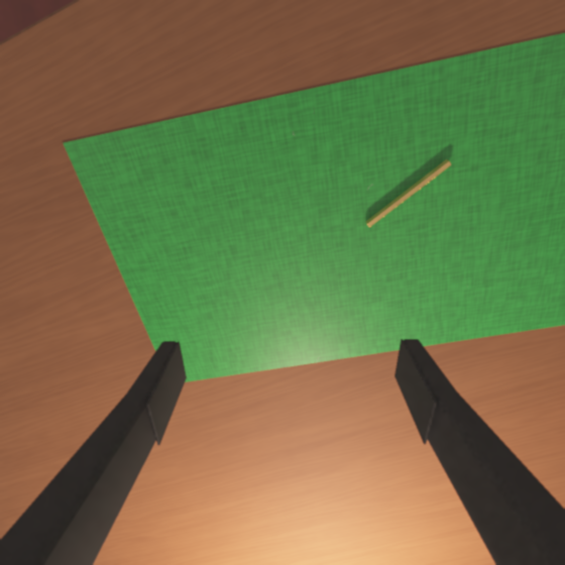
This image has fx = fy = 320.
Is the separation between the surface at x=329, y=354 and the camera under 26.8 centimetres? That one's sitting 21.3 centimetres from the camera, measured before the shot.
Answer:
yes
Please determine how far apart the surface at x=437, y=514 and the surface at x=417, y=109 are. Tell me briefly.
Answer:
It comes to 33.3 centimetres.
